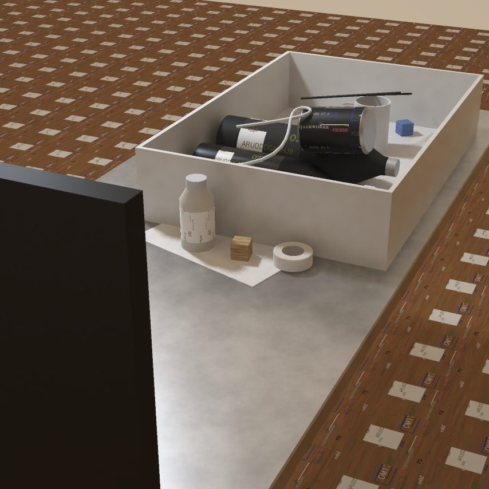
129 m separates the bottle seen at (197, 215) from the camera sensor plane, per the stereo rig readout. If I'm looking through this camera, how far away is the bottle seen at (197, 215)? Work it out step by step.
129 m can't be right, so I'll go by the picture.
Physical span: about 11.4 cm
Edges: (196, 173), (198, 252)
Span in the image = sqrt((198 - 196)^2 + (252 - 173)^2) = 79 px
Focal length: about 900 px
Depth = focal length * physical span / span in the image = 900 * 11.4 / 79 = 129.9 cm
